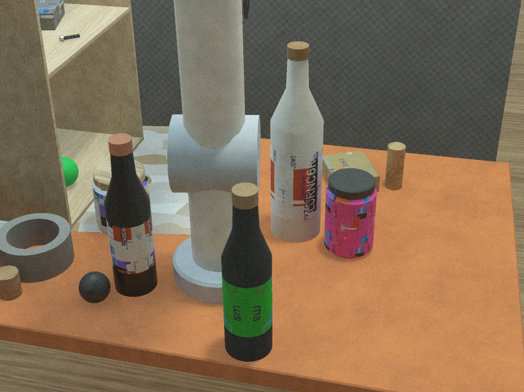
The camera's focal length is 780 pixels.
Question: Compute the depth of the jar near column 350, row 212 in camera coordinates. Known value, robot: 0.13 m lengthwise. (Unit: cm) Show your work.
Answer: Real size = 13.0 cm (your figure)
Endpoints: (348, 258), (352, 168)
Apparent size = sqrt((352 - 348)**2 + (258 - 168)**2) = 90 px
Distance from the camera = focal length * real size / apparent size = 780 * 13.0 / 90 = 112.7 cm
